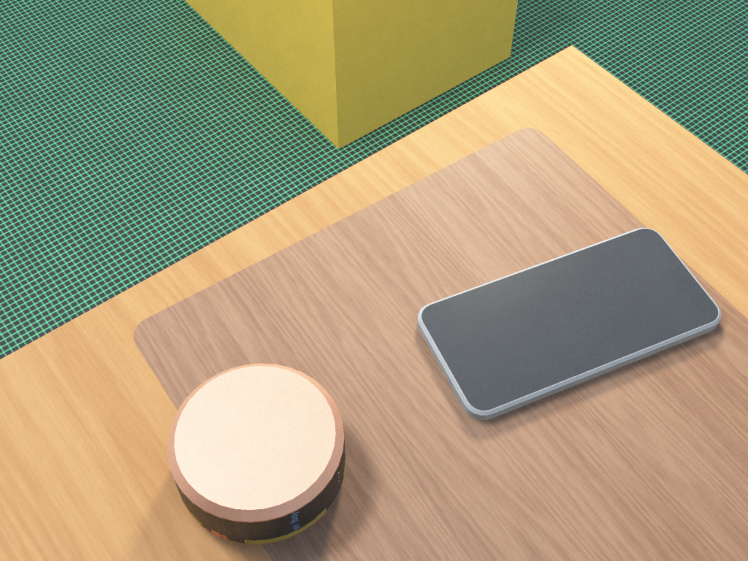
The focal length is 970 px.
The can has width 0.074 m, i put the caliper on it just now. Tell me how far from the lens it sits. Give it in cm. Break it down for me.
Actual size ≈ 7.4 cm (given)
Edge pixels: (168, 462), (344, 446)
Apparent size = sqrt((344 - 168)^2 + (462 - 446)^2) = 177 px
Depth = focal length * actual size / apparent size = 970 * 7.4 / 177 = 40.6 cm
